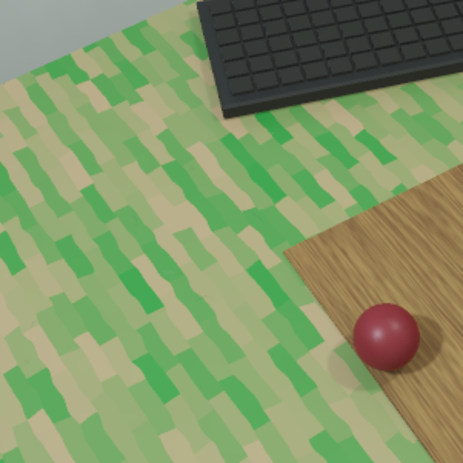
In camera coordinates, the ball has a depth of 59 cm.
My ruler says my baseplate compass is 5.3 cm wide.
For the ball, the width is 4 cm.
